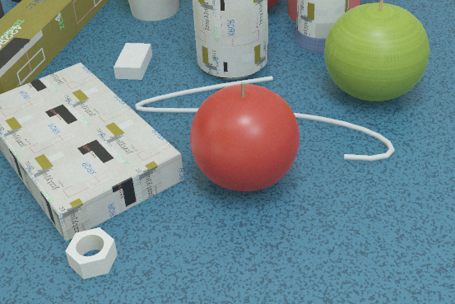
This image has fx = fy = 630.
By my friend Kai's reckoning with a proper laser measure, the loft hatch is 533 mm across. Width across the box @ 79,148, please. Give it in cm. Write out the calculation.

Depth ≈ 45.0 cm
Endpoints: (24, 181), (128, 107)
Apparent size = √((128 - 24)² + (181 - 107)²) = 128 px
Physical size = depth · apparent size / focal length = 45.0 · 128 / 630 = 9.1 cm
